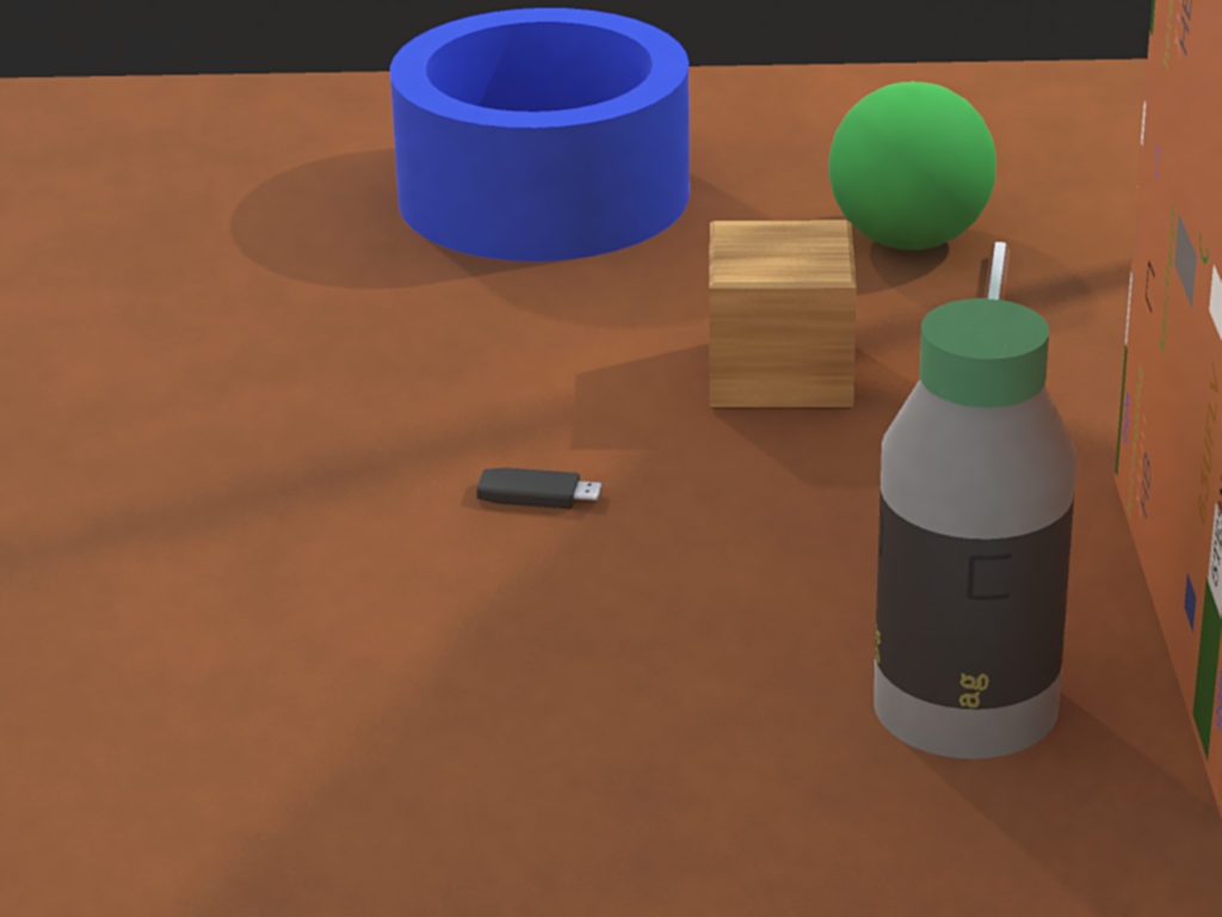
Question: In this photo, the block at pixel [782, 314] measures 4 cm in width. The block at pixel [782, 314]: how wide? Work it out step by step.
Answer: Real span = 4.0 cm (your figure)
There's nothing to calculate: the width is 4.0 cm.
